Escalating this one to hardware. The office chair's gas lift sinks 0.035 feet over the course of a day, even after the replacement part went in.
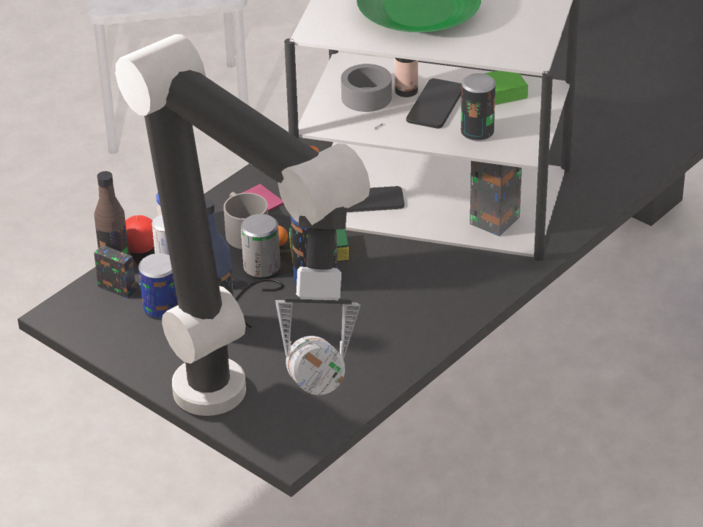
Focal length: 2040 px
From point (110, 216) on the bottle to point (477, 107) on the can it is 2.5 feet.
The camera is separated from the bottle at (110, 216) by 13.1 feet.
